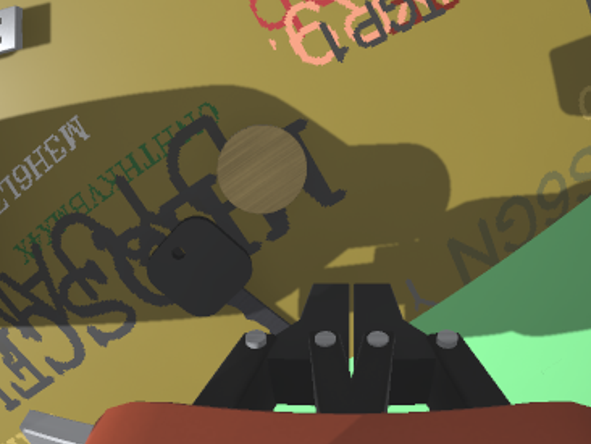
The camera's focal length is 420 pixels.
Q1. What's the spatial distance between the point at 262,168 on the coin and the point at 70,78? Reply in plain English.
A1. The 3D distance between the point at 262,168 on the coin and the point at 70,78 comes to 6.2 cm.

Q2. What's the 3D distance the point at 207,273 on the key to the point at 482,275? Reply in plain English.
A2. Measured point to point, the point at 207,273 on the key and the point at 482,275 are 9.8 cm apart.

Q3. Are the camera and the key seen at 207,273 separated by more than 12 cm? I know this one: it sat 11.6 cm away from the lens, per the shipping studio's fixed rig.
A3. Nope

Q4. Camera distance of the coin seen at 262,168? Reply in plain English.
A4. The range from the camera to the coin seen at 262,168 is 11 cm.

